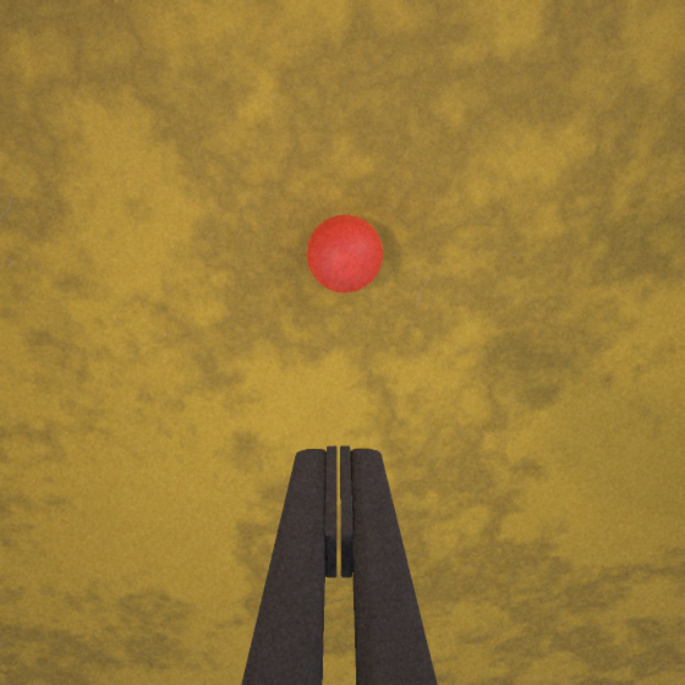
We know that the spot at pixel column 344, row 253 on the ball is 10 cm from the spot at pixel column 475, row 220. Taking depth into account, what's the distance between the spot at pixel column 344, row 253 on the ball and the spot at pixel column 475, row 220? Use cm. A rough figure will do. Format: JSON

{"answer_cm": 10}

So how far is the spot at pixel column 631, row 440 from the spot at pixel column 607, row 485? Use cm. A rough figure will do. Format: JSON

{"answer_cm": 5}

